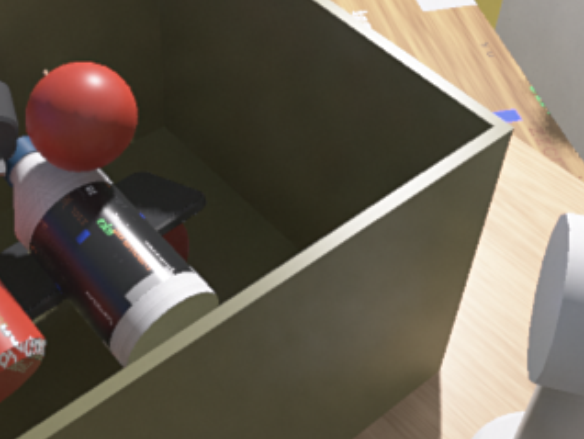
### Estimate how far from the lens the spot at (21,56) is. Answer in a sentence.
It's roughly 25.5 inches from the lens.

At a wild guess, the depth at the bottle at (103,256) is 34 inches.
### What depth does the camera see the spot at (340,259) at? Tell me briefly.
Estimated at 18.1 inches.

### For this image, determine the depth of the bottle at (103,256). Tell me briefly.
Depth: 20.9 inches.

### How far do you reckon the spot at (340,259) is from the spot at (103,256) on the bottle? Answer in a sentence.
My estimate is 5.6 inches.

